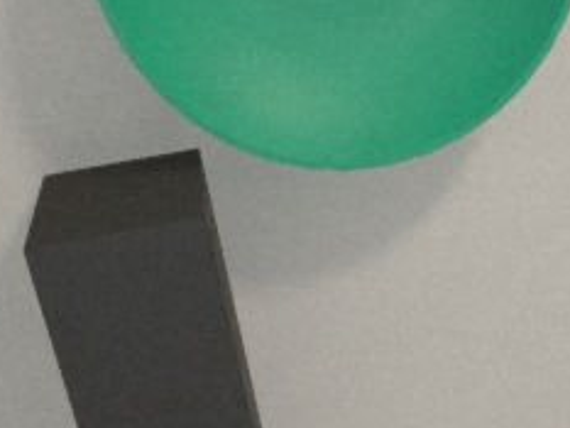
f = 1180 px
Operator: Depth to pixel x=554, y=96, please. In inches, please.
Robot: 17.6 in
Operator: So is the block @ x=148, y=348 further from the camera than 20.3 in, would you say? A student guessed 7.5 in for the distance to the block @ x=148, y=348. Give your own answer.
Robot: No
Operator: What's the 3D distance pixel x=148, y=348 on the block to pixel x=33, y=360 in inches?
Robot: 3.7 in
